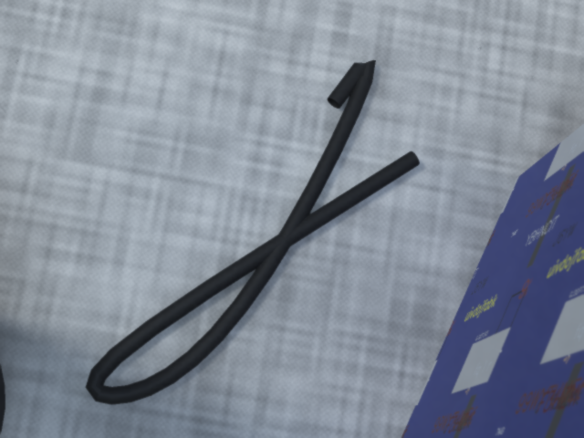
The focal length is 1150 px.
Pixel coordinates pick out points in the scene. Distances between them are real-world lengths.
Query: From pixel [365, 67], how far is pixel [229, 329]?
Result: Around 12 centimetres, point to point.
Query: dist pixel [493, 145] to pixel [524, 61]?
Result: Estimated: 4 centimetres.
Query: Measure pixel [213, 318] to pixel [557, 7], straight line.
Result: Looks like 19 centimetres.
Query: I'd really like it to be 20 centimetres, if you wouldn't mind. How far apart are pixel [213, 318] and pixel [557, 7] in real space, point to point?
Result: 19 centimetres or so.
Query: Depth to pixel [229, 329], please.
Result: Roughly 42 centimetres from the viewpoint.
